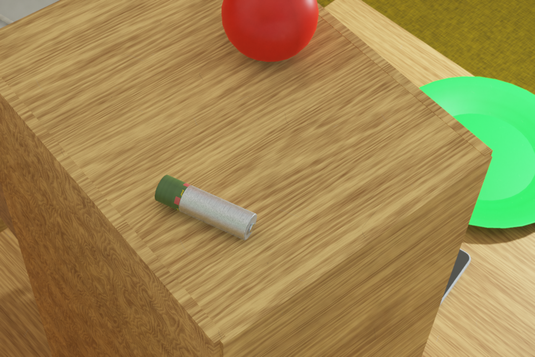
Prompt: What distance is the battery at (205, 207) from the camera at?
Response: Somewhere near 61.3 centimeters.

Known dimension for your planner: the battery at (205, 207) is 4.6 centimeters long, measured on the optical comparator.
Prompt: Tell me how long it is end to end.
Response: I'll go with the given 4.6 centimeters.

